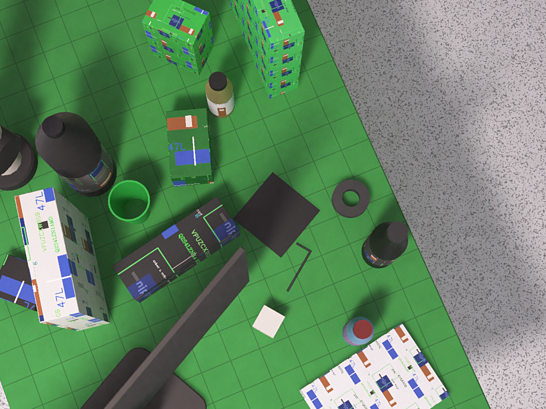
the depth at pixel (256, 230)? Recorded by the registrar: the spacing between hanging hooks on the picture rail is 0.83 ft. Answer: Relative to the camera, pixel (256, 230) sits at a depth of 5.2 ft.
